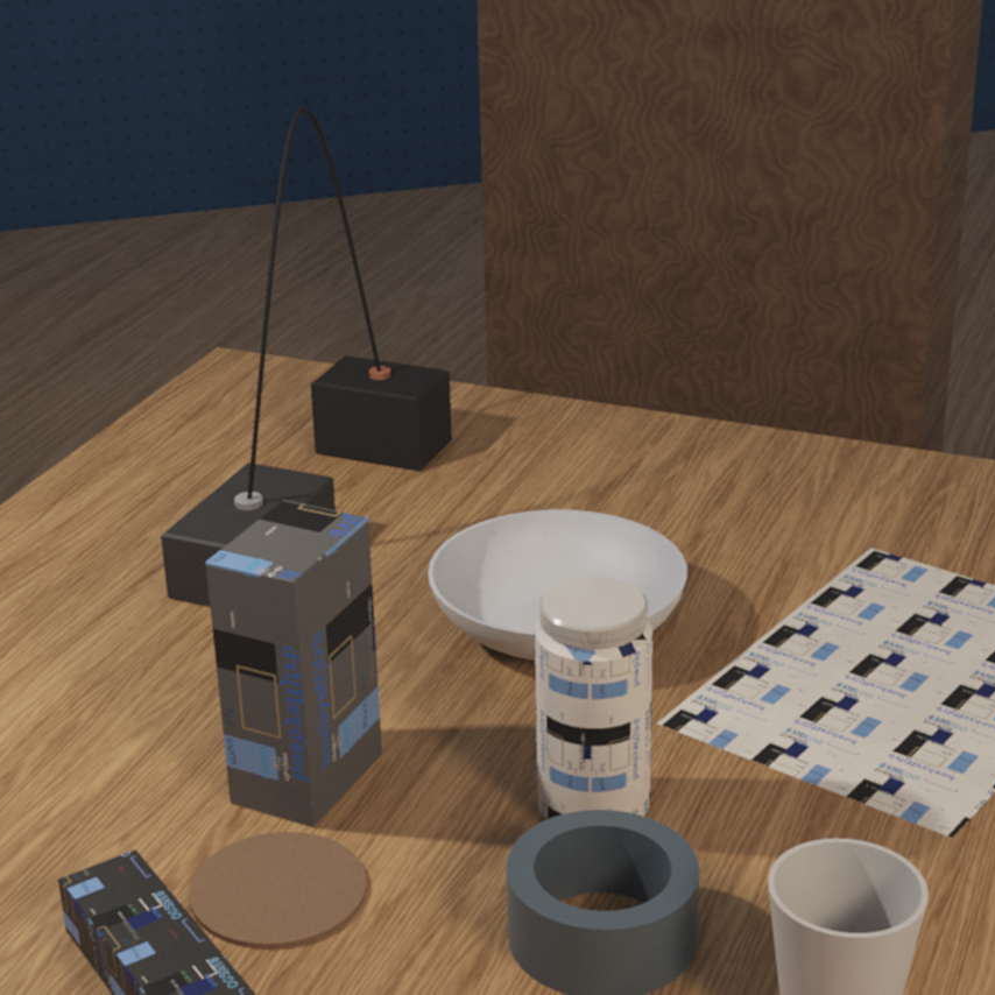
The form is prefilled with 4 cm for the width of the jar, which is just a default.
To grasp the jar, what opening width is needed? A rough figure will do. 7 cm
